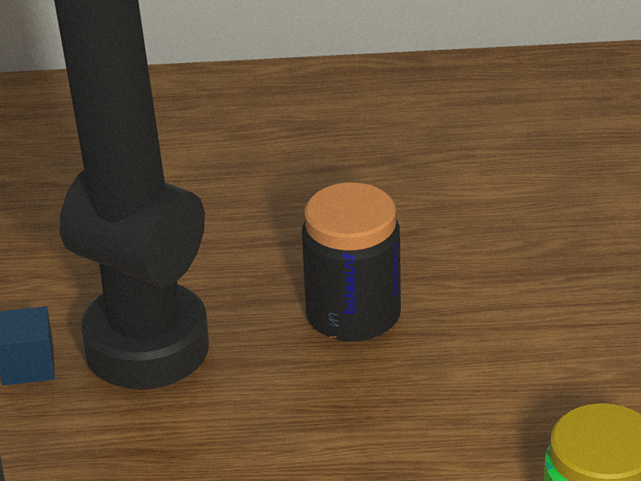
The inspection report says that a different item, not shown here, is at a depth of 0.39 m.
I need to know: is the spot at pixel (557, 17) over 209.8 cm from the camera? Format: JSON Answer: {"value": false}
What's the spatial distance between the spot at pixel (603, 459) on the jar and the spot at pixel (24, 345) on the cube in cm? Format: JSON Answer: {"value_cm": 43.6}
